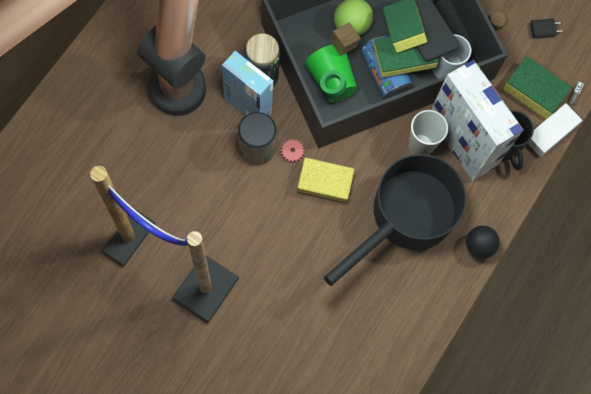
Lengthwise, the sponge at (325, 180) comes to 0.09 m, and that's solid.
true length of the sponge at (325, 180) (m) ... 0.09
